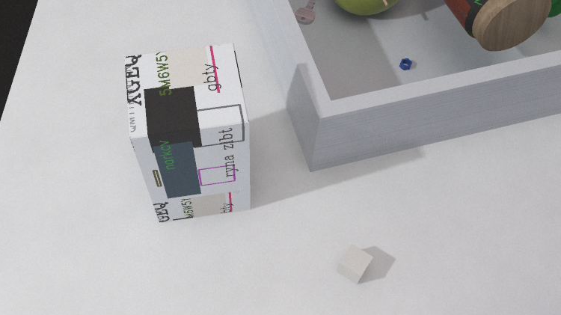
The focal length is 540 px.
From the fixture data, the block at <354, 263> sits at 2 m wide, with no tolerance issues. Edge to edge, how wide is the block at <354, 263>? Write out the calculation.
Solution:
2 m can't be right, so I'll go by the picture.
Depth ~ 38.9 cm
Opposite edges: (342, 256), (365, 270)
Apparent size = sqrt((365 - 342)**2 + (270 - 256)**2) = 27 px
True size = depth * apparent size / focal length = 38.9 * 27 / 540 = 1.9 cm
